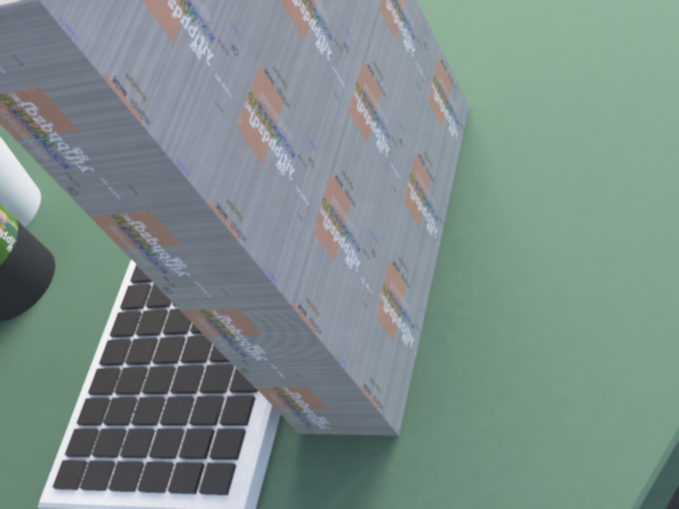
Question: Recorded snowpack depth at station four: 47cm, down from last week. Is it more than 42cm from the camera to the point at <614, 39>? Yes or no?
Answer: yes

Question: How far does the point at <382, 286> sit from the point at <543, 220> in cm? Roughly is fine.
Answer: 10cm

